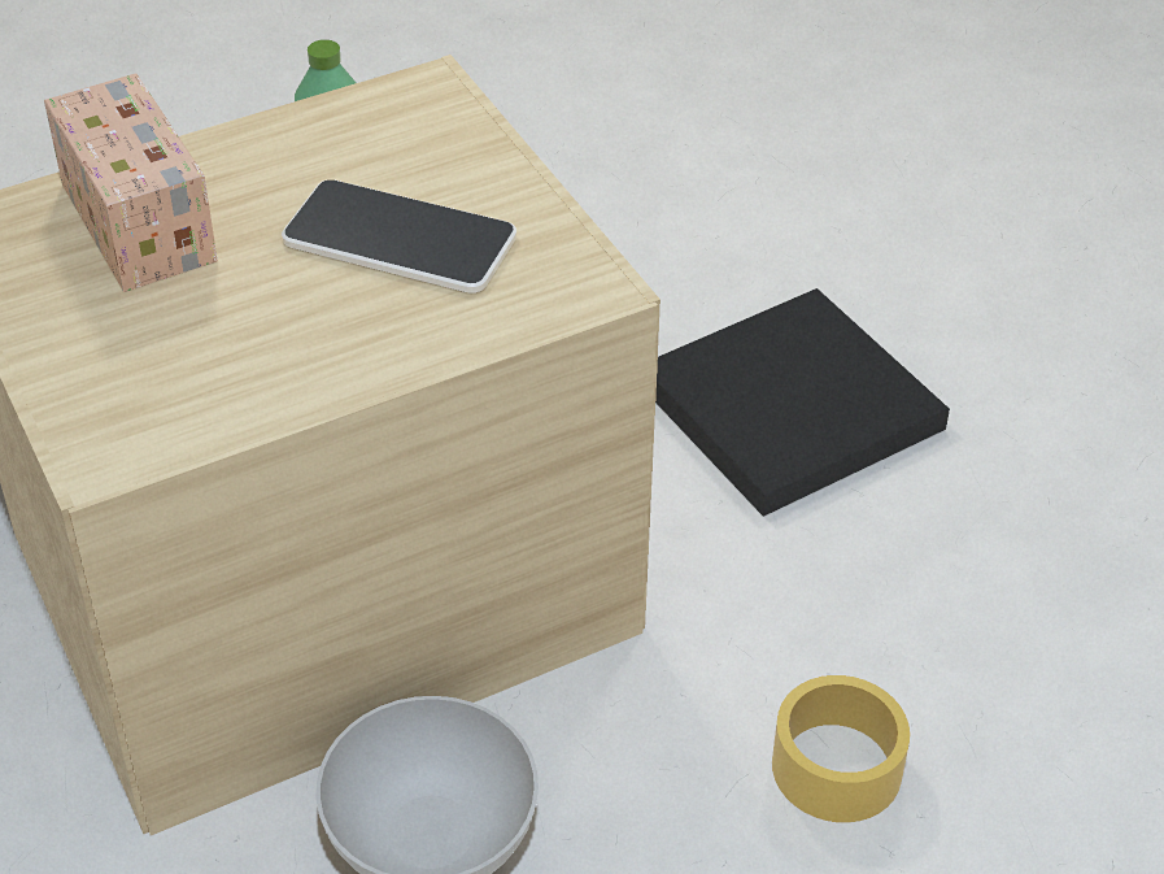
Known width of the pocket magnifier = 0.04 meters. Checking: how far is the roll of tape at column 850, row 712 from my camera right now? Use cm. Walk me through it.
Physical span ~ 9.1 cm
Endpoints: (775, 740), (907, 757)
Span in the image = sqrt((907 - 775)**2 + (757 - 740)**2) = 133 px
Focal length ~ 1980 px
Distance = focal length * physical span / span in the image = 1980 * 9.1 / 133 = 135.5 cm
